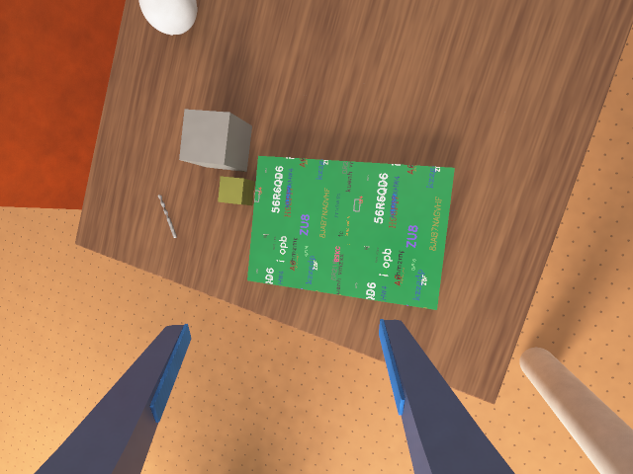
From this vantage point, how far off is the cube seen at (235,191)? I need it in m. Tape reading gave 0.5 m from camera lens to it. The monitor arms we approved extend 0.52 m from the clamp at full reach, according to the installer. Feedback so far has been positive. 0.5 meters
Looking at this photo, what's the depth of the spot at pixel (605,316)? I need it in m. 1.086 meters
